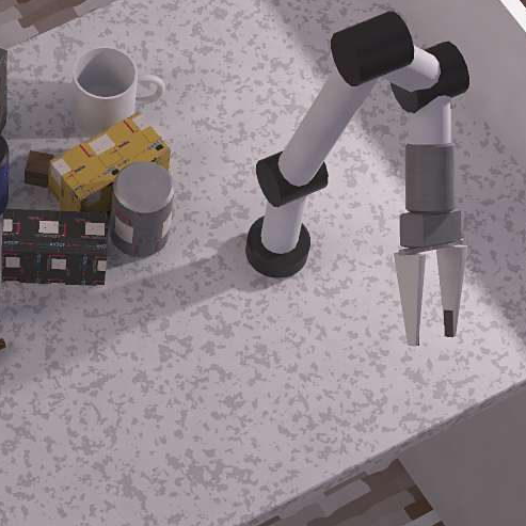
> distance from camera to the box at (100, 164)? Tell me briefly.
2.93 metres from the camera.
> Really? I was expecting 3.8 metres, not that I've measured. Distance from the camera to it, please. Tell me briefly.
2.93 metres, roughly.
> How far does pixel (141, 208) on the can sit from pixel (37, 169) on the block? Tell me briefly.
Estimated: 0.18 metres.
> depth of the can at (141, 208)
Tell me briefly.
The depth is 2.86 metres.
